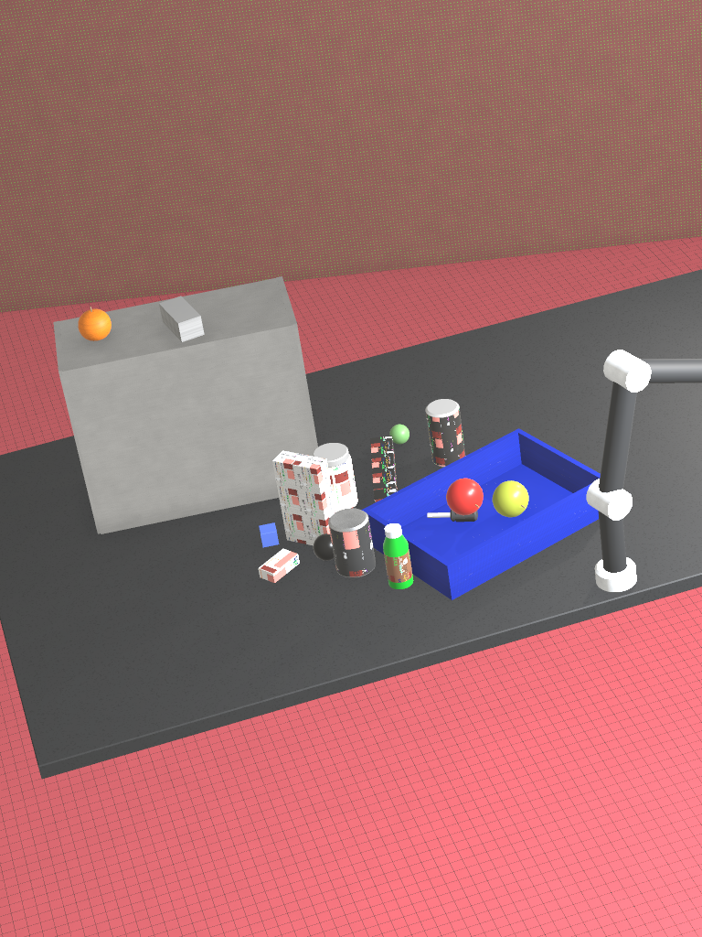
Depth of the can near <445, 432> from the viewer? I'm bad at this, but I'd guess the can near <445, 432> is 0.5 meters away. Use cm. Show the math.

Actual size ≈ 6.6 cm
Edge pixels: (428, 435), (462, 430)
Apparent size = √((462 - 428)² + (435 - 430)²) = 34 px
Focal length ≈ 2130 px
Depth = focal length · actual size / apparent size = 2130 · 6.6 / 34 = 413.5 cm
